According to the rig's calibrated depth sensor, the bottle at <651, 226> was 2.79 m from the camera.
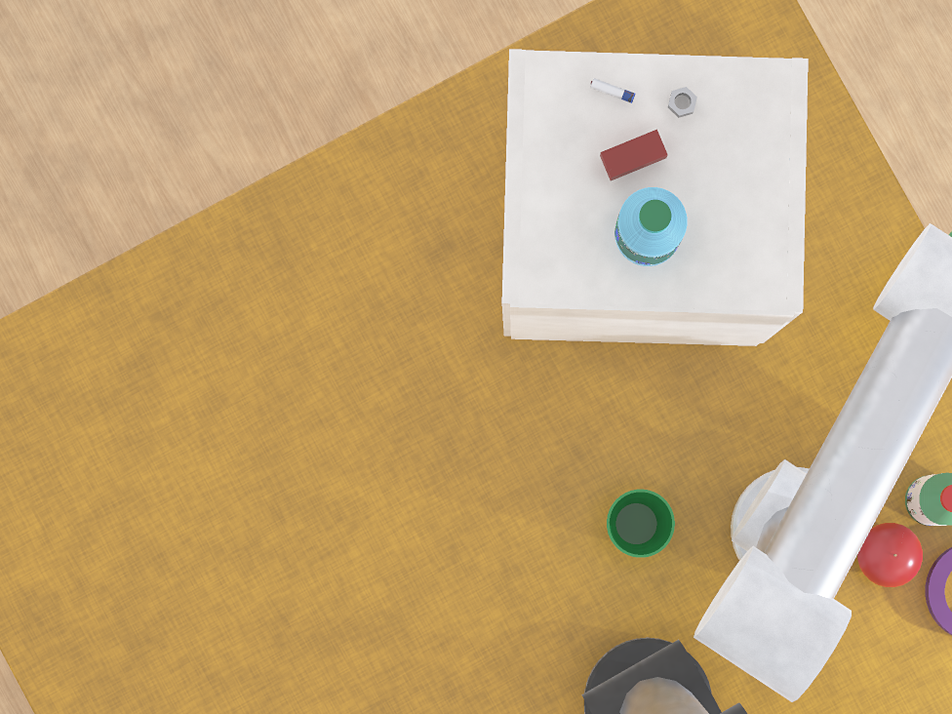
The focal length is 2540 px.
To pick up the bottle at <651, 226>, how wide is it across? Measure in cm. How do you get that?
Depth ≈ 279.0 cm (as stated)
Edges: (620, 211), (679, 241)
Apparent span = √((679 - 620)² + (241 - 211)²) = 66 px
Real span = depth · apparent span / focal length = 279.0 · 66 / 2540 = 7.2 cm
